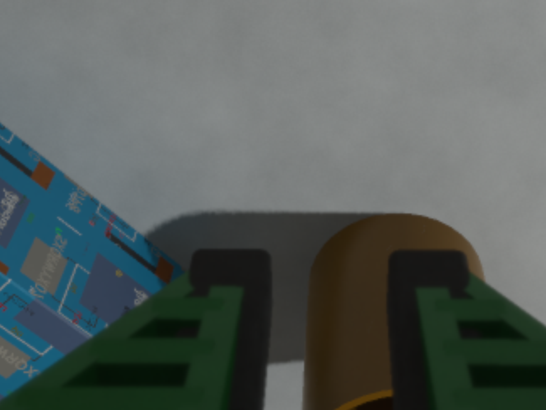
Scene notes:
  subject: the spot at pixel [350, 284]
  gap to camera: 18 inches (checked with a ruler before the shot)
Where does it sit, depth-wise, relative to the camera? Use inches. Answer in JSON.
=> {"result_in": 18}
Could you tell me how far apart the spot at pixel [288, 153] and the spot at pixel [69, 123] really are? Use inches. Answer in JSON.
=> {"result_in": 4.1}
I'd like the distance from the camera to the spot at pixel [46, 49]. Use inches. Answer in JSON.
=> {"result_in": 18}
